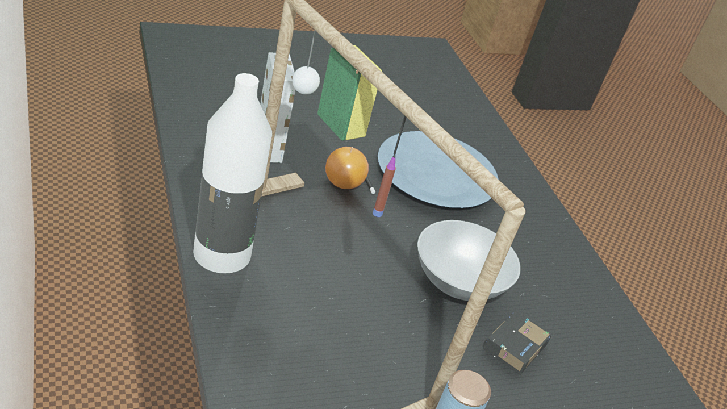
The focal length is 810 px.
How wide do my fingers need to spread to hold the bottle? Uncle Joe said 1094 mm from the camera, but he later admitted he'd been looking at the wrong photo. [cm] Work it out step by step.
Distance ≈ 113.0 cm
Edges: (202, 169), (264, 176)
Apparent size = √((264 - 202)² + (176 - 169)²) = 62 px
Real size = distance · apparent size / focal length = 113.0 · 62 / 810 = 8.6 cm
